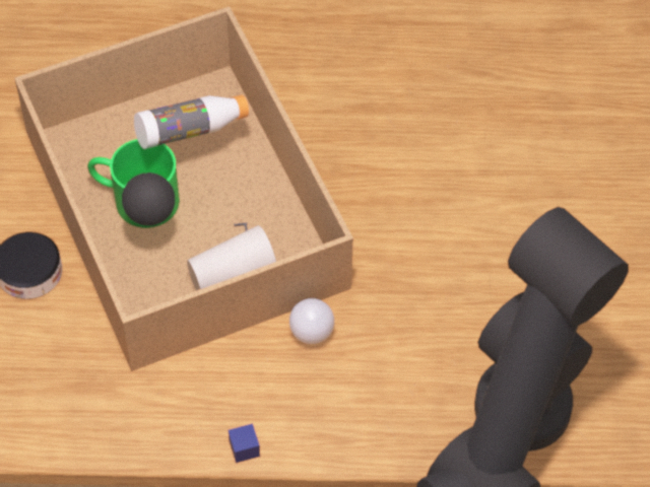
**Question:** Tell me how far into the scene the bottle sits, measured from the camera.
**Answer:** Its depth is about 240 cm.

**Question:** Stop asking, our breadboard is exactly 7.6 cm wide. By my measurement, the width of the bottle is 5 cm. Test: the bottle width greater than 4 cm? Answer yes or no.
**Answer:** yes

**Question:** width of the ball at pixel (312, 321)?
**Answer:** 6 cm

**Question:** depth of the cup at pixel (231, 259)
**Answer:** It's 252 cm away.

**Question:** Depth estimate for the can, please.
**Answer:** 255 cm.

